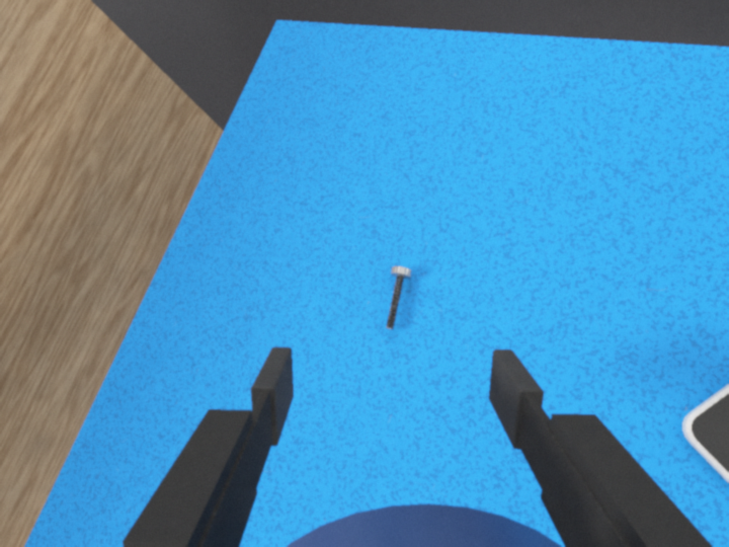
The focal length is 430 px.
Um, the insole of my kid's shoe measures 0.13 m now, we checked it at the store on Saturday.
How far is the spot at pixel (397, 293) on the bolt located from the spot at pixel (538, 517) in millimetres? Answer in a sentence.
The Euclidean distance from the spot at pixel (397, 293) on the bolt to the spot at pixel (538, 517) measures 154 millimetres.
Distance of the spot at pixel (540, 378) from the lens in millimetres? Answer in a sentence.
The depth of the spot at pixel (540, 378) is 260 millimetres.
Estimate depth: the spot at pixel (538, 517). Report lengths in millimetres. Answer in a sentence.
The z-distance from the camera to the spot at pixel (538, 517) is 240 millimetres.
